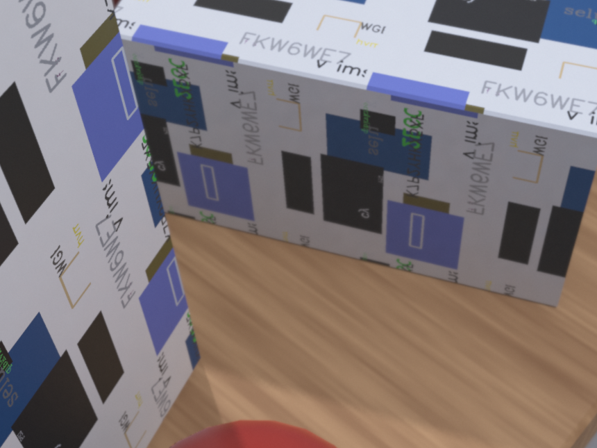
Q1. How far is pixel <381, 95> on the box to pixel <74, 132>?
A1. 8.6 centimetres

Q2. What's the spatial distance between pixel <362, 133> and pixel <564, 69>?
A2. 5.4 centimetres

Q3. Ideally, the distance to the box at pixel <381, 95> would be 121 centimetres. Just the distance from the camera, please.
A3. 24 centimetres

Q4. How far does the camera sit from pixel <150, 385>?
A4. 25.2 centimetres

